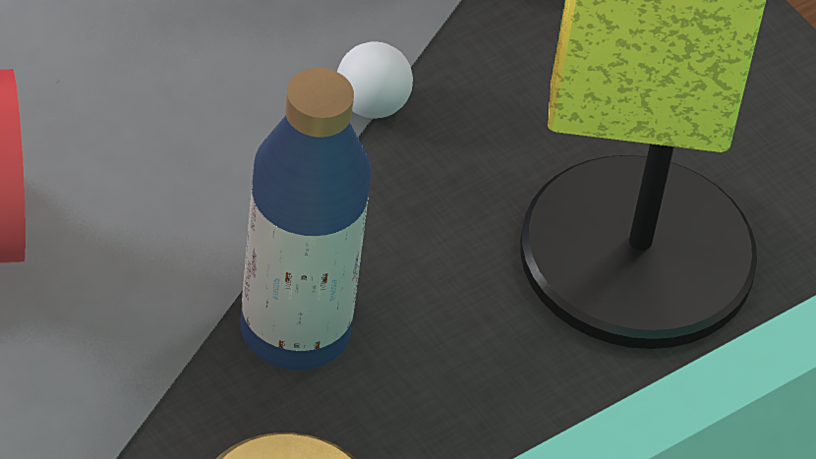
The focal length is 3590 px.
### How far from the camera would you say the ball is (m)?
I'd say 1.79 m.

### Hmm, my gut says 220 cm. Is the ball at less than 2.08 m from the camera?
yep

